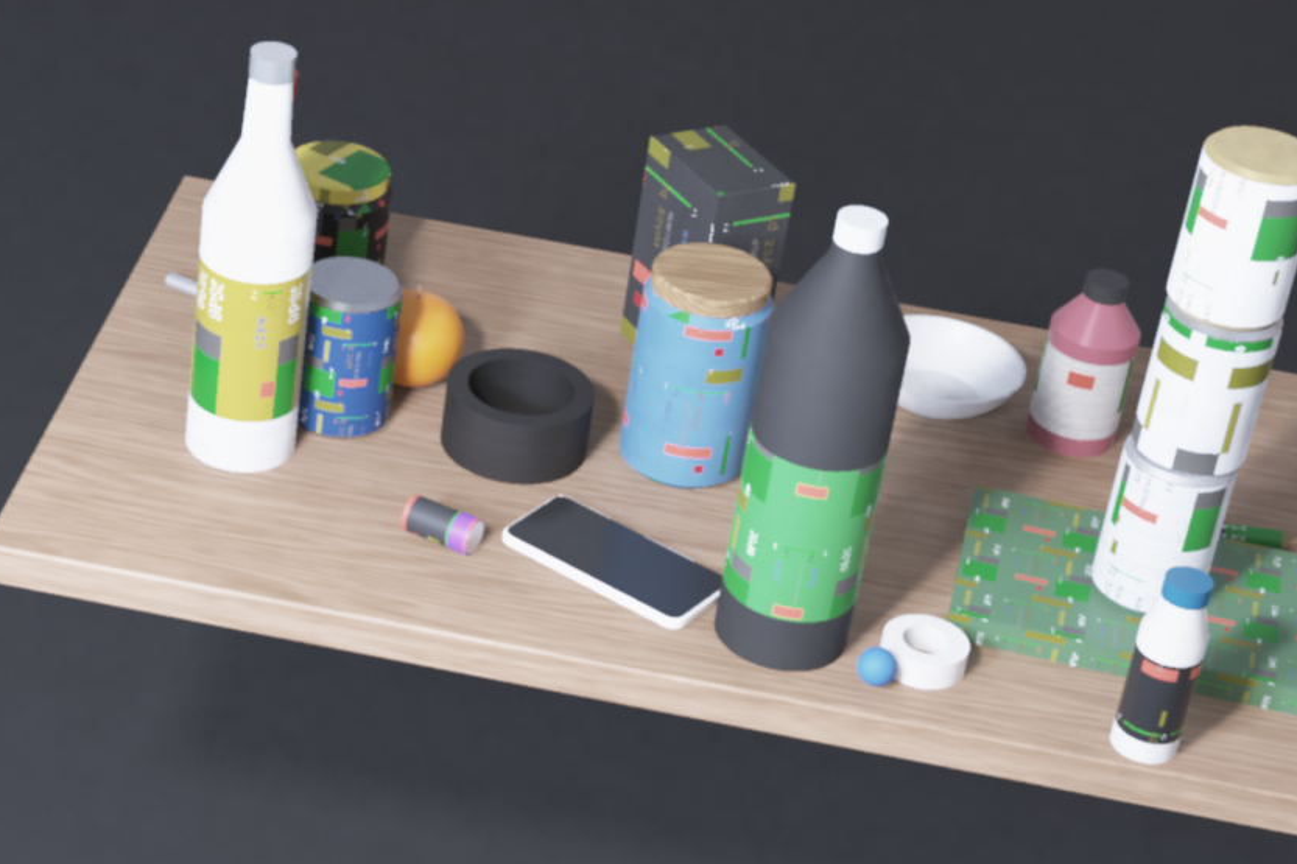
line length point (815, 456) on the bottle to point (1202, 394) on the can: 0.26 m
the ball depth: 2.12 m
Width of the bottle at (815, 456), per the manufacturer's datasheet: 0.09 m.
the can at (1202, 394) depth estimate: 2.2 m
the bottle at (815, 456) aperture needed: 0.09 m
